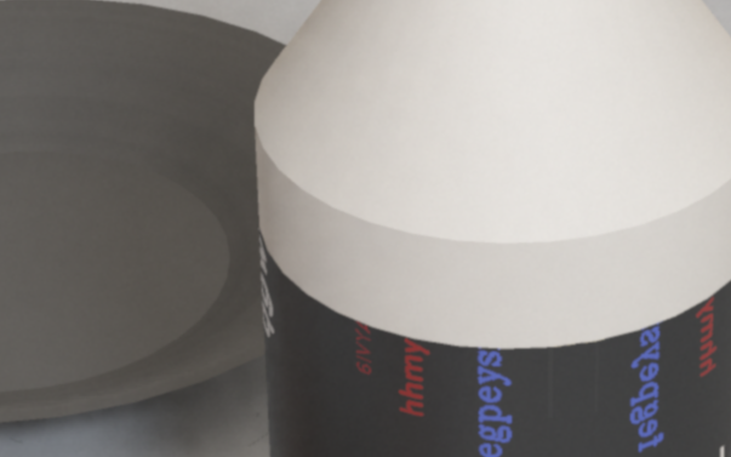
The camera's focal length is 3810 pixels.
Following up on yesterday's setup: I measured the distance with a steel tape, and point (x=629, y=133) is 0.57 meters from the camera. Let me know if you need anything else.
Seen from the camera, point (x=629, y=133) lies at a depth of 0.57 meters.
